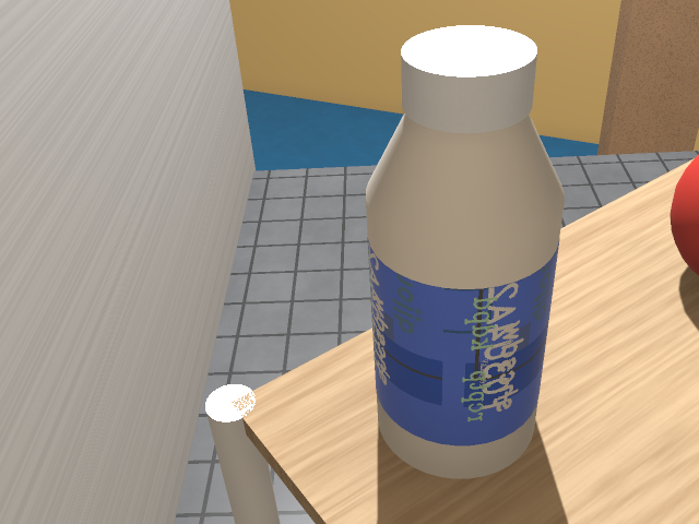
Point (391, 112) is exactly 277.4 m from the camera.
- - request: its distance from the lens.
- 277.4 m can't be right. It looks like about 277.4 cm.
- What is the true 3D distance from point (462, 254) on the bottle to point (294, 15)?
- around 271.4 cm
